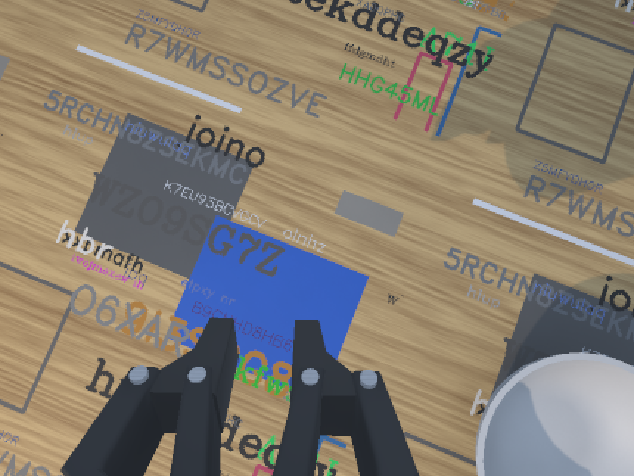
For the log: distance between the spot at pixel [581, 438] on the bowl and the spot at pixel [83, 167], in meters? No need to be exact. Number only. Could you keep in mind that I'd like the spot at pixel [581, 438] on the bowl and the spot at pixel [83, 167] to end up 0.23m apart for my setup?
0.3
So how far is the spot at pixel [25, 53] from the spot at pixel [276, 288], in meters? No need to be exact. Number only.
0.2
